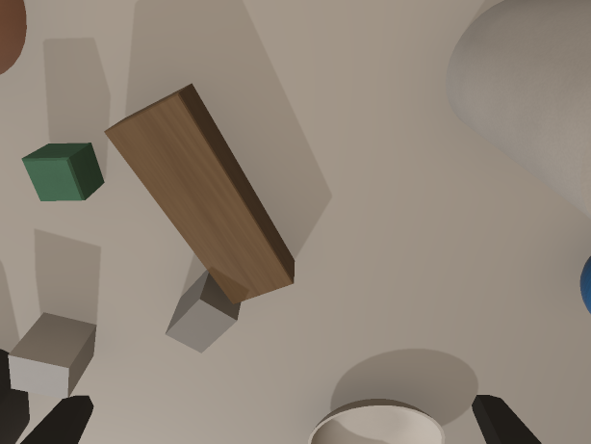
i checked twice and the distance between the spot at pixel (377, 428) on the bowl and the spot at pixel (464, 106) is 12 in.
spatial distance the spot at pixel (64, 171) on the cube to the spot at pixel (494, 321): 11.8 in.
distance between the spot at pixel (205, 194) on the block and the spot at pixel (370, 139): 3.7 in.
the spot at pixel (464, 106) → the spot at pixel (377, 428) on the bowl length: 12 in.
